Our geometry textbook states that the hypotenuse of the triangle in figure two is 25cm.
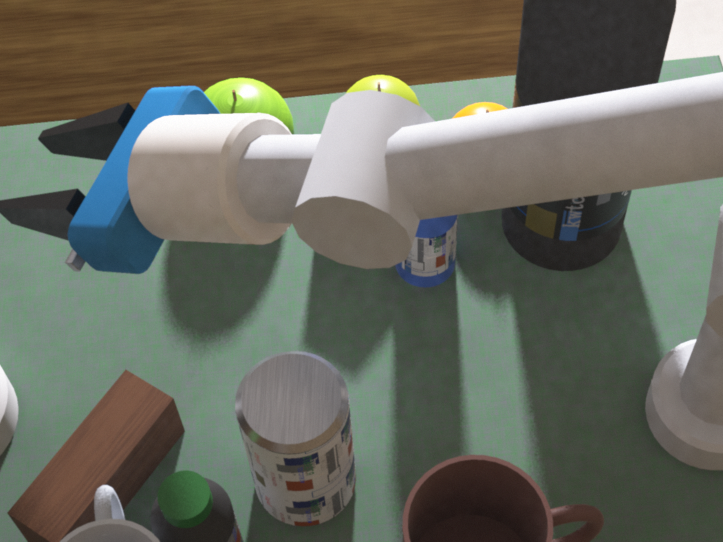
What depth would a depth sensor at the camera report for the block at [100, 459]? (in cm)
81.4 centimeters
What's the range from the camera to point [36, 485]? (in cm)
80.6 centimeters
